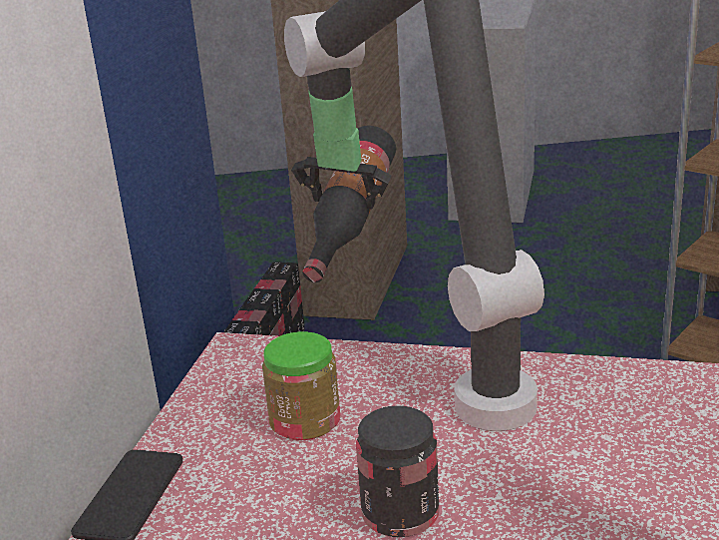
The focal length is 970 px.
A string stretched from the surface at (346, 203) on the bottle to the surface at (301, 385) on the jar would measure 38.7 centimeters.
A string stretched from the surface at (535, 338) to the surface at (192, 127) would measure 109.3 centimeters.
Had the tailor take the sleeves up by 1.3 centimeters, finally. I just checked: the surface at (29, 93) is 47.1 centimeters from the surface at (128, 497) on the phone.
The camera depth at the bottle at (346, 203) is 141.3 centimeters.
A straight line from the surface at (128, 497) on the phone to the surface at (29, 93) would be 47.1 centimeters long.
